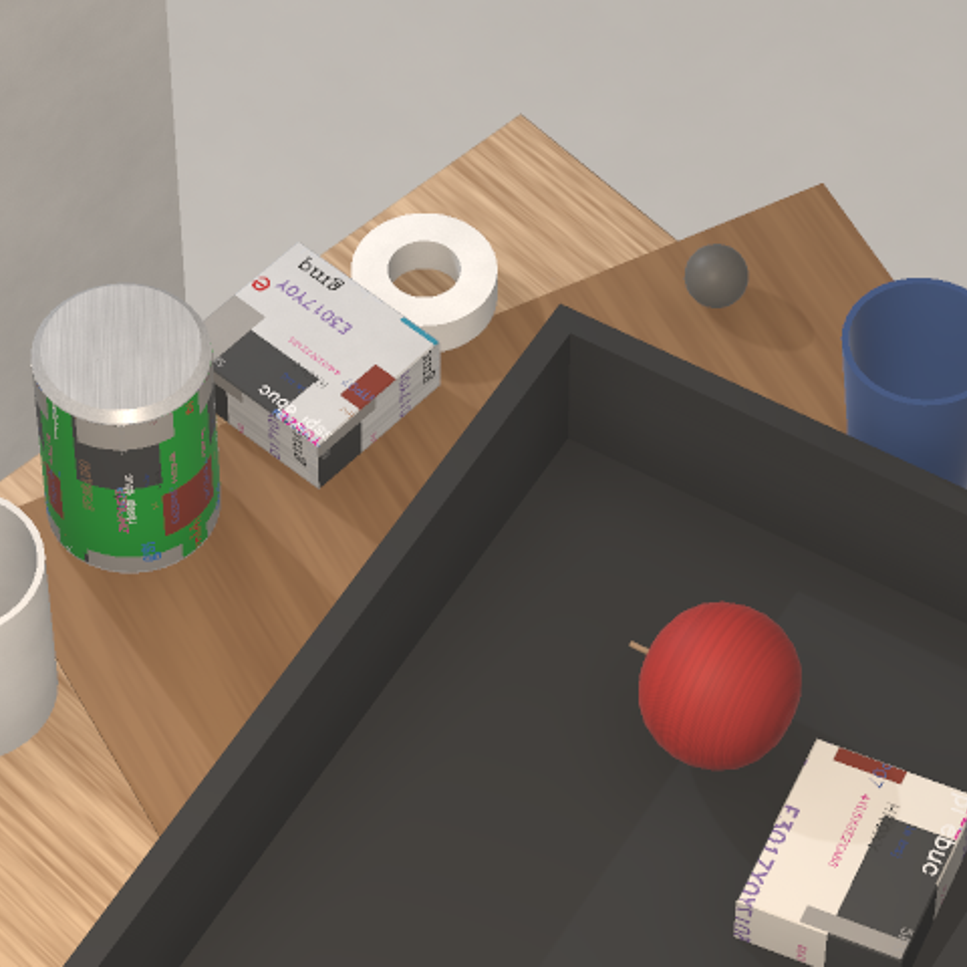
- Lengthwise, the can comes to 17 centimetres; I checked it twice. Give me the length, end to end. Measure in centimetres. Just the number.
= 17
